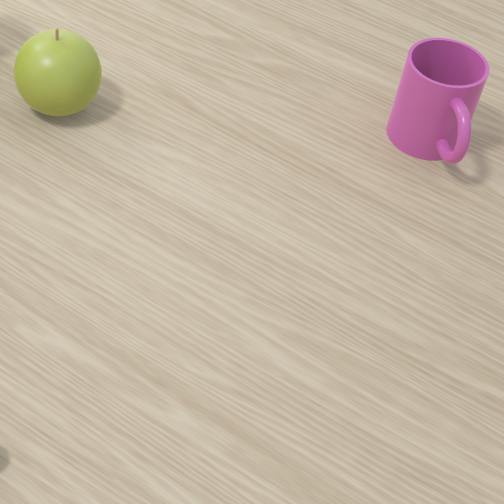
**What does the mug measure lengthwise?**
100 millimetres or so.

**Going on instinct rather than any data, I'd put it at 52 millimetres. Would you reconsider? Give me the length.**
Maybe 100 millimetres.

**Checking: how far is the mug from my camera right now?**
Looks like 800 millimetres.

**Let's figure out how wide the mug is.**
That'd be about 64 millimetres.

